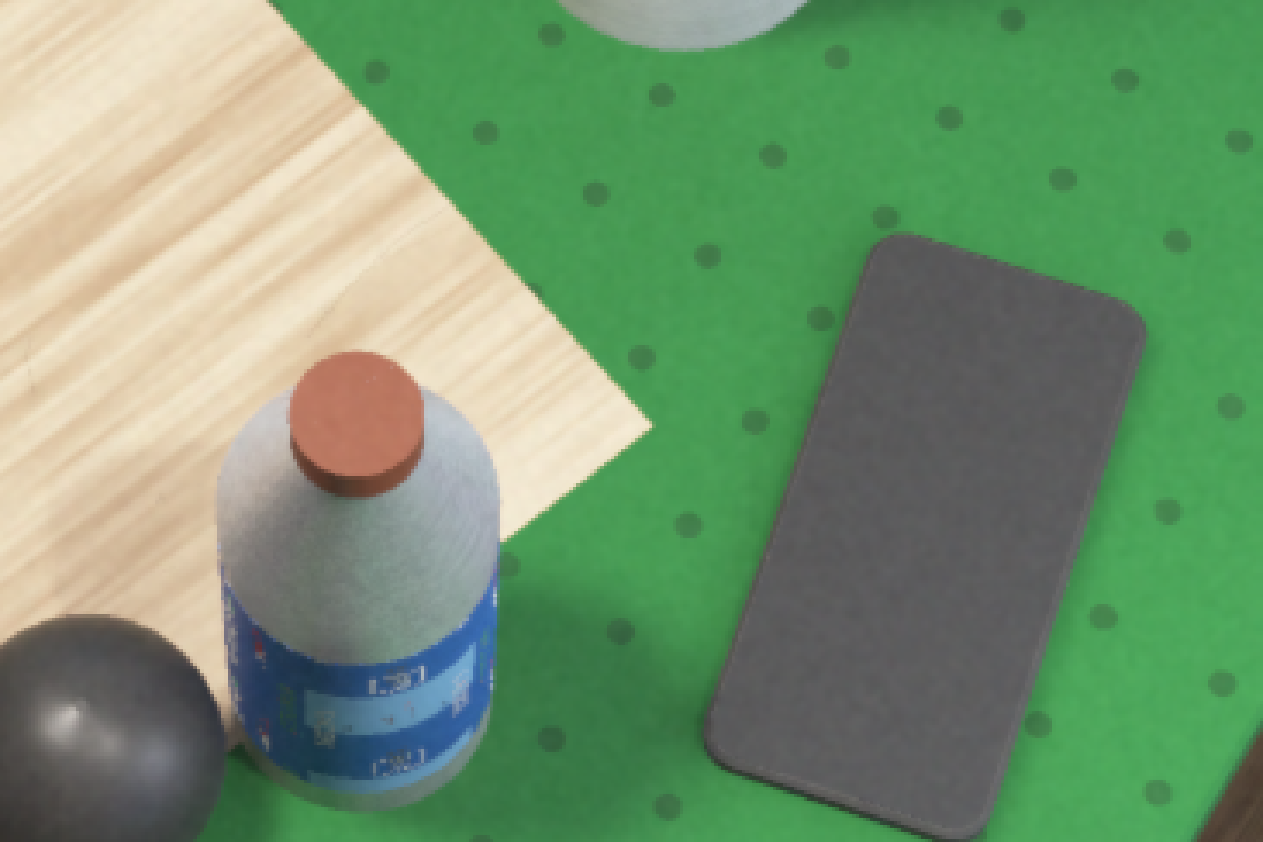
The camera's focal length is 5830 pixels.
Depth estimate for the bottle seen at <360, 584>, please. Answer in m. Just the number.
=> 1.31
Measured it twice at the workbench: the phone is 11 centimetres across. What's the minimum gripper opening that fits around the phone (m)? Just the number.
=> 0.11
